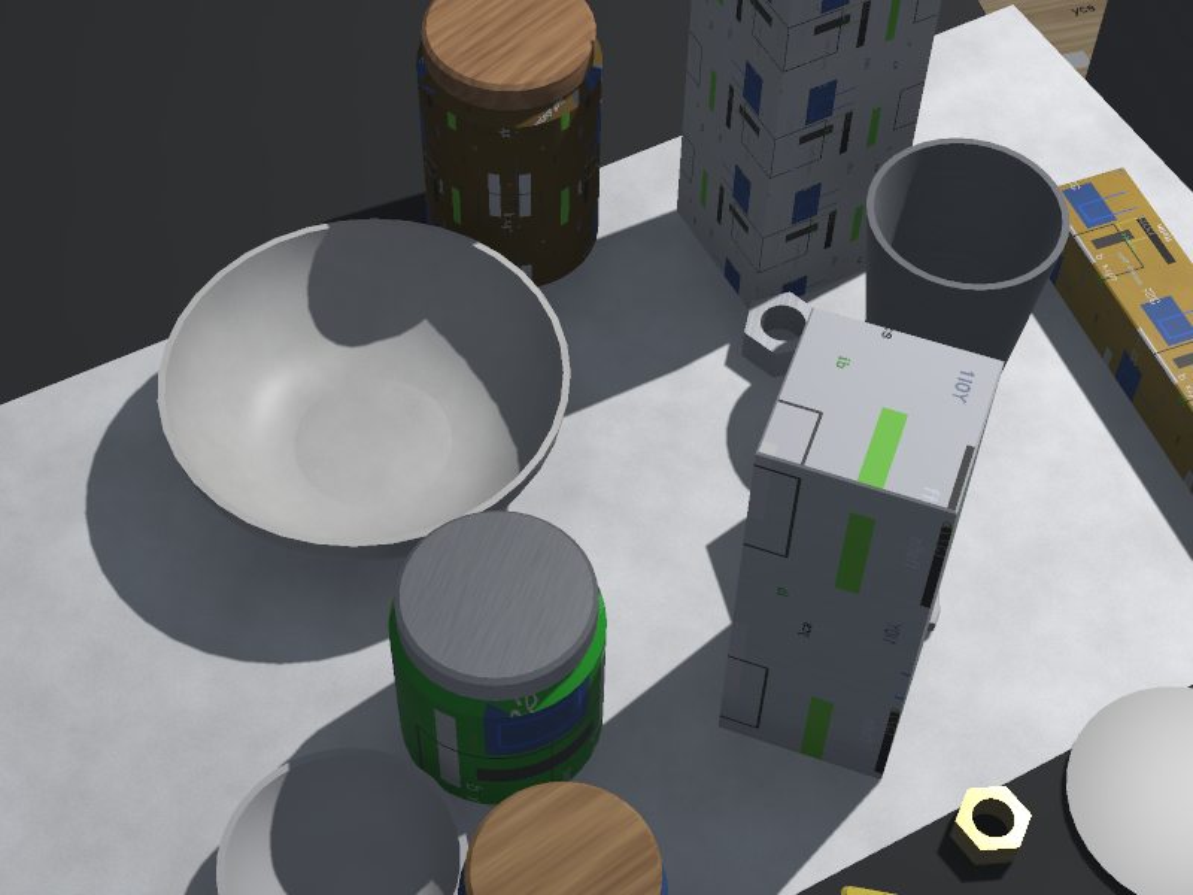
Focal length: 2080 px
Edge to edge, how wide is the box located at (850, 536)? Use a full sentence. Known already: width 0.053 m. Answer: The true width of the box located at (850, 536) is 0.053 m.
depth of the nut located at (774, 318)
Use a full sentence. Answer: The range from the camera to the nut located at (774, 318) is 0.739 m.
